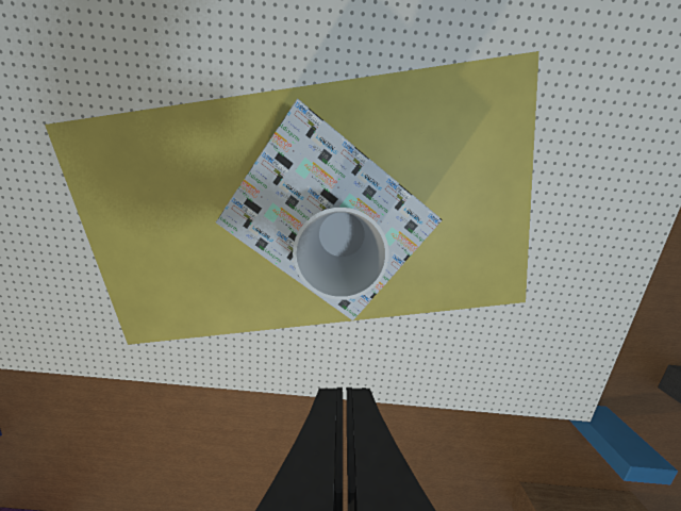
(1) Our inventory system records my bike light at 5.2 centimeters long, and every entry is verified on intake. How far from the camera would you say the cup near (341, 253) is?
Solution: About 33.1 centimeters.
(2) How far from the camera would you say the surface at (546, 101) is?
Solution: About 37.4 centimeters.
